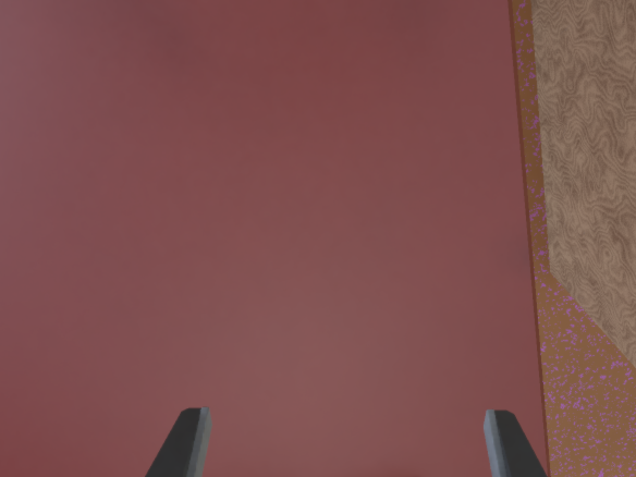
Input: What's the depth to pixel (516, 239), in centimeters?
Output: I'd say 23.1 cm.
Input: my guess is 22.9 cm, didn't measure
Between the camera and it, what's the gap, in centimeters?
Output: I'd say 23.1 cm.
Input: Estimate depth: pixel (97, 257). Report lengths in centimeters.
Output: I'd say 22.3 cm.
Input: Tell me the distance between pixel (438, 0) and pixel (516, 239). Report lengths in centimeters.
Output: Roughly 8.4 cm in a straight line.
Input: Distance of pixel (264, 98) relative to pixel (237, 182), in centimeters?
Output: I get 2.8 cm.
